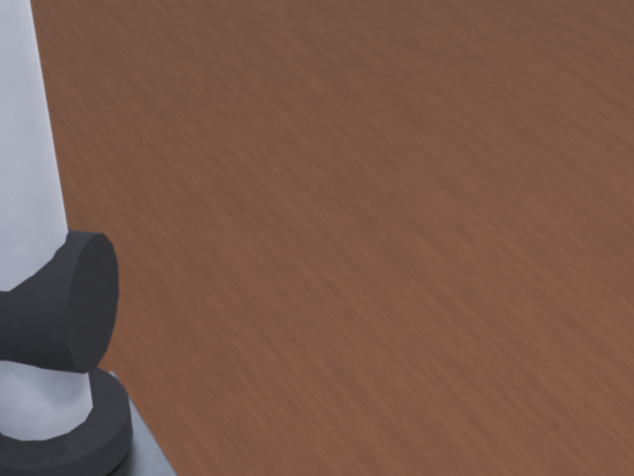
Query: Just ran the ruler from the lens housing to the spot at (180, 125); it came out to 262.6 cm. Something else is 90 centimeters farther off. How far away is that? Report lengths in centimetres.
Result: 352.6 centimeters
